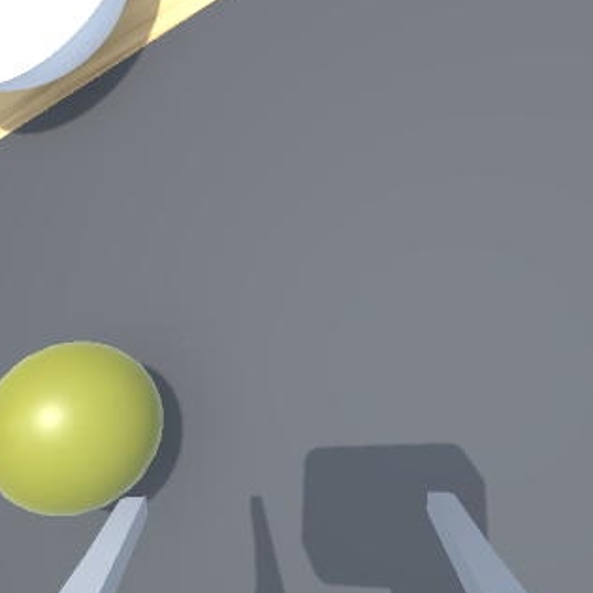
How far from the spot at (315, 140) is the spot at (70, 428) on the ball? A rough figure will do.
Roughly 6 inches.
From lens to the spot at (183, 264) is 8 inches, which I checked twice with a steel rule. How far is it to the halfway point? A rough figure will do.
4 inches.
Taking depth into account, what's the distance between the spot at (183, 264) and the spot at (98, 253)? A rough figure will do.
Roughly 2 inches.
